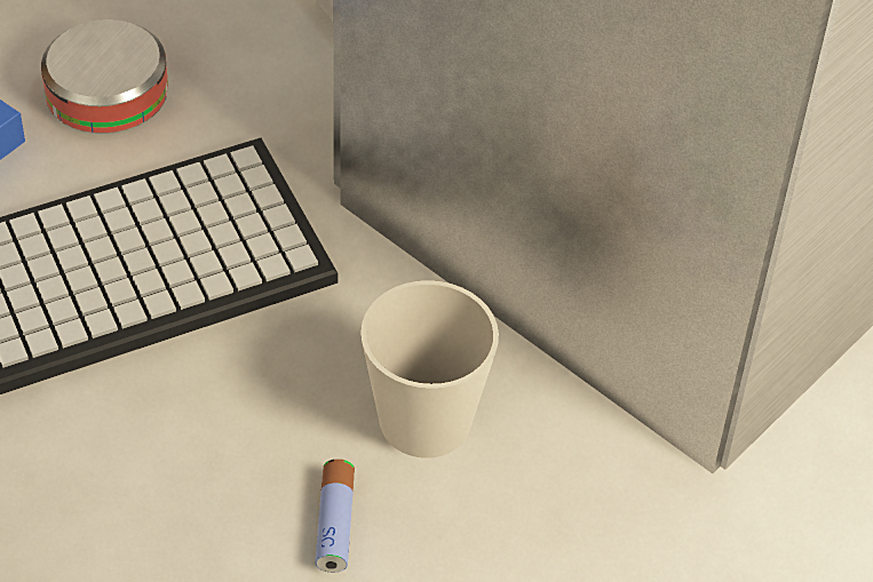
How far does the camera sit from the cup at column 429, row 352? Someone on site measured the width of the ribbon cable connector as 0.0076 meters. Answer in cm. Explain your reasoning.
True size: about 7.3 cm
Edges: (364, 348), (483, 387)
Apparent size = sqrt((483 - 364)^2 + (387 - 348)^2) = 125 px
Focal length: about 1970 px
Distance = focal length * true size / apparent size = 1970 * 7.3 / 125 = 115.0 cm
